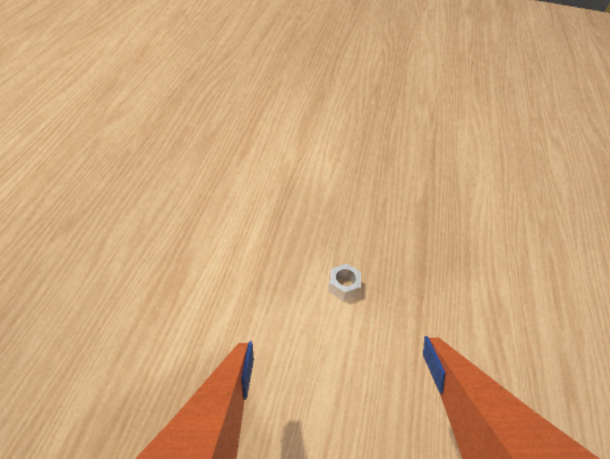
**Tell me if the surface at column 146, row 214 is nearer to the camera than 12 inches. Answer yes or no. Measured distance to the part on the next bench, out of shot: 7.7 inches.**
yes

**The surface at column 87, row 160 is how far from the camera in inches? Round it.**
11 inches

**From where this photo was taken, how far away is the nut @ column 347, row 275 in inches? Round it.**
9 inches

